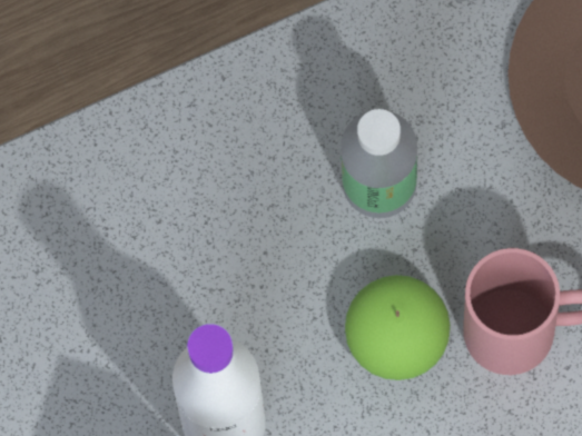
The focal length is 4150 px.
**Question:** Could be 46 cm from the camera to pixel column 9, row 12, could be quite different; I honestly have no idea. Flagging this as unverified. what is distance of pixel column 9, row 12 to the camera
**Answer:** Roughly 395 cm.

